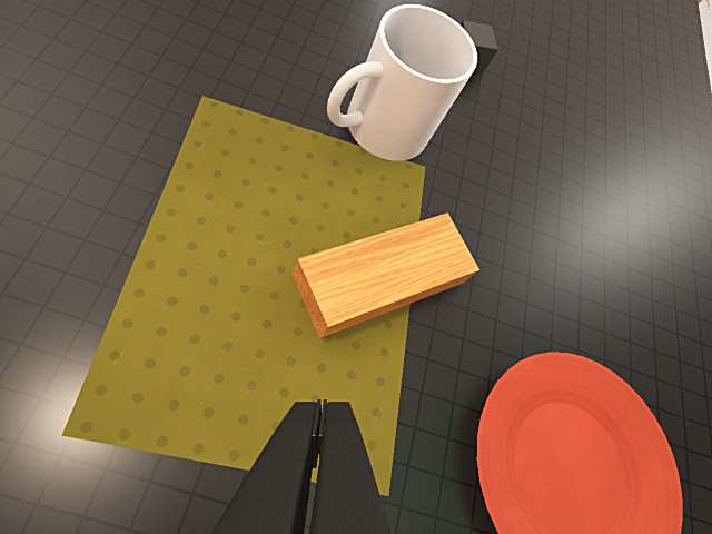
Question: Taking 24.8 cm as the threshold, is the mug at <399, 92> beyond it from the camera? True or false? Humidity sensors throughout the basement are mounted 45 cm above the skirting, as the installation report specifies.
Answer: true

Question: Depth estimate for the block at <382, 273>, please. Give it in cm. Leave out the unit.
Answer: 35.1

